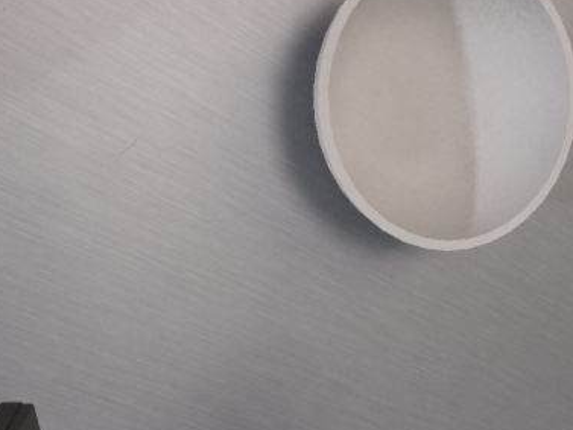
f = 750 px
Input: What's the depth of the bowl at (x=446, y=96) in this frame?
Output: 24.7 cm
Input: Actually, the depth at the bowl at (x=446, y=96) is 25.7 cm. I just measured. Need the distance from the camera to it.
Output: 25.7 cm
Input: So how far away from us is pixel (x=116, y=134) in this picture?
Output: 22.6 cm
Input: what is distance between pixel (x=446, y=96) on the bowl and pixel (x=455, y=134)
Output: 1.4 cm
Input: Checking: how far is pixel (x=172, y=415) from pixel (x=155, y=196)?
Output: 7 cm
